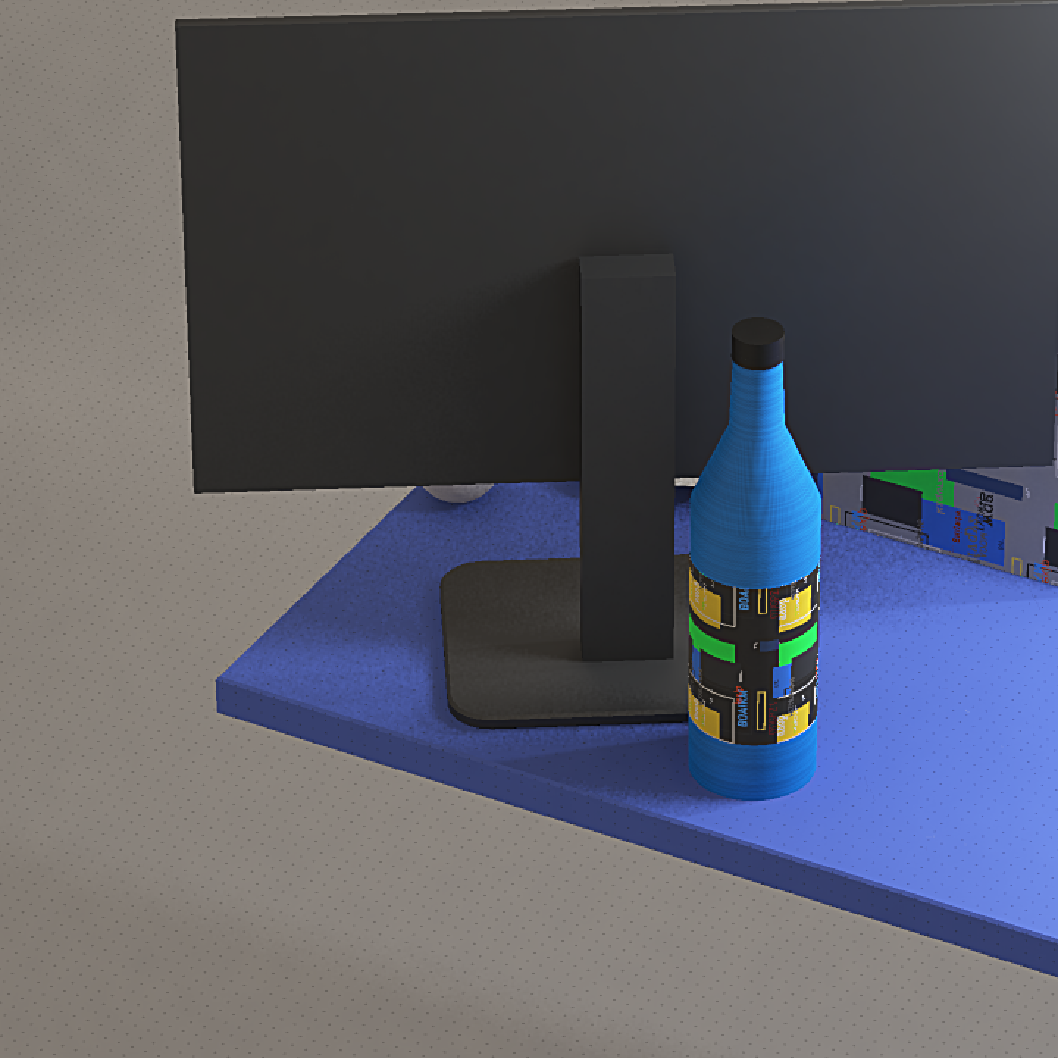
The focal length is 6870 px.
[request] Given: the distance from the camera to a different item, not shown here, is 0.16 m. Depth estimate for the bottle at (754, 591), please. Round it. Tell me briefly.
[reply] Roughly 4 m from the viewpoint.
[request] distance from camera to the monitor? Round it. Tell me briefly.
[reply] It's about 4 m away.
